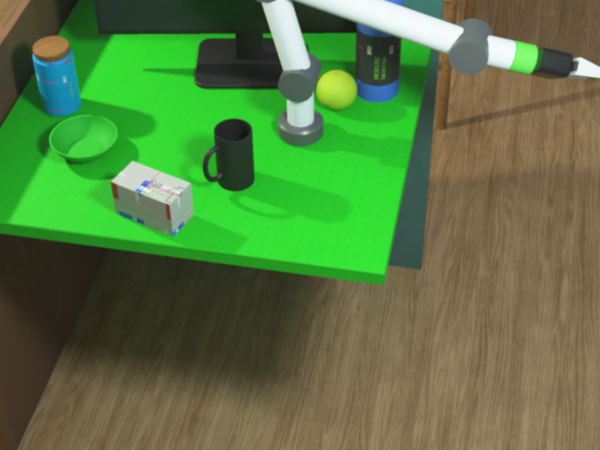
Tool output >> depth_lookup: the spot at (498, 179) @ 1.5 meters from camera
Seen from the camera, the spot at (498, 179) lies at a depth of 1.5 meters.
